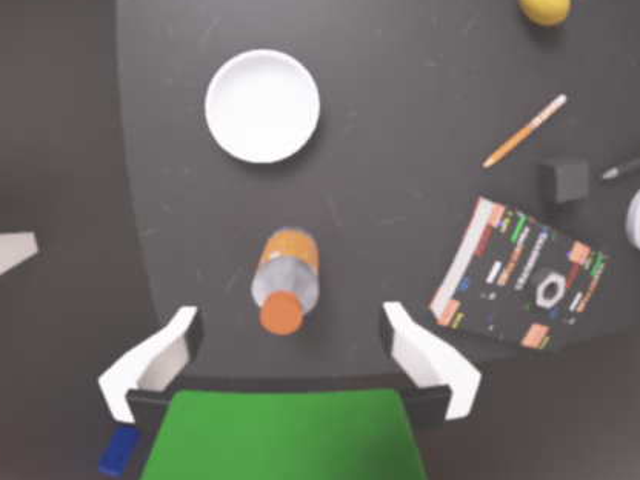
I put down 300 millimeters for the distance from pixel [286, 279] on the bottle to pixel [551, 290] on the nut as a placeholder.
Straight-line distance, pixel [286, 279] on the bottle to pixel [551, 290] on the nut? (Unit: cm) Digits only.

30.9

